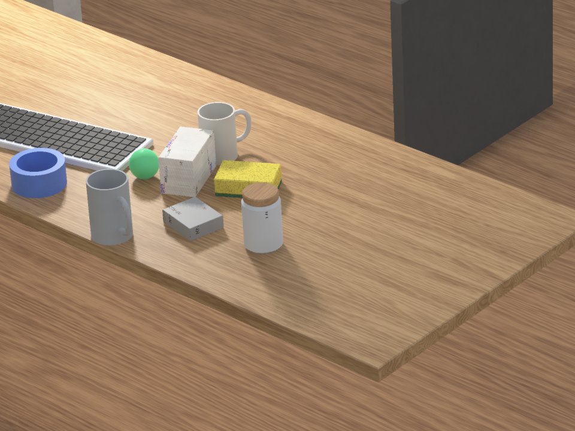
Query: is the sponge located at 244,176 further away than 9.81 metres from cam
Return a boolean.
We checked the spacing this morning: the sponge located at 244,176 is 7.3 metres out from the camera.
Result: false
